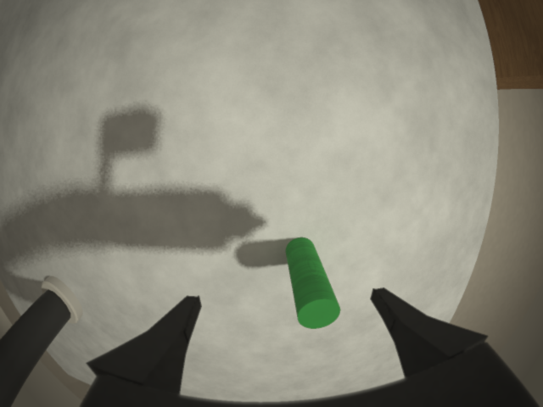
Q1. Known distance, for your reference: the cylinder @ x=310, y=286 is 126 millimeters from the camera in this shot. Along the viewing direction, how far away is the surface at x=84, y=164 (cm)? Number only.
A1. 16

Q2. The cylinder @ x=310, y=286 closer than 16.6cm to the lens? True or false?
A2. True.

